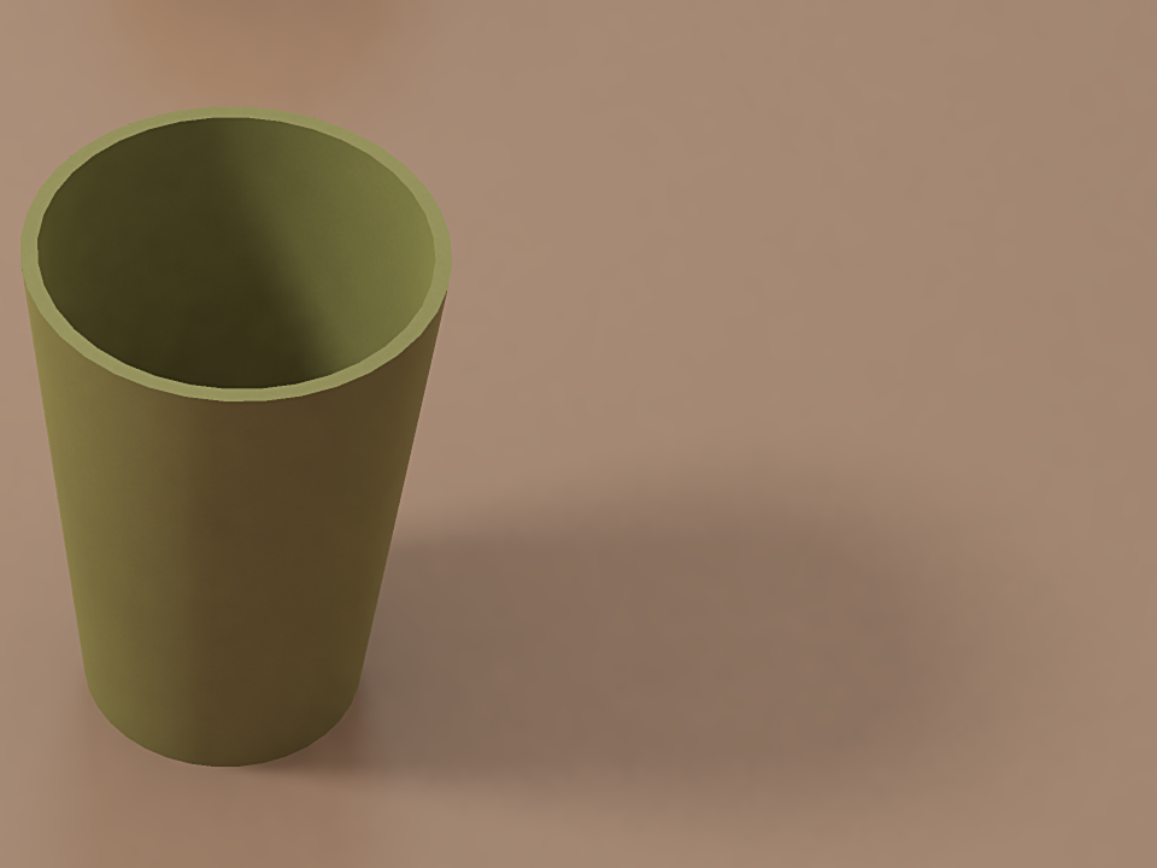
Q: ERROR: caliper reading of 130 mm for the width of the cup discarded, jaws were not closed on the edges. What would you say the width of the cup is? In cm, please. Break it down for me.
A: Distance: about 84.9 cm
Opposite edges: (41, 393), (405, 475)
Span in pixels = sqrt((405 - 41)^2 + (475 - 393)^2) = 373 px
Focal length: about 4740 px
Physical span = distance * span in pixels / focal length = 84.9 * 373 / 4740 = 6.7 cm
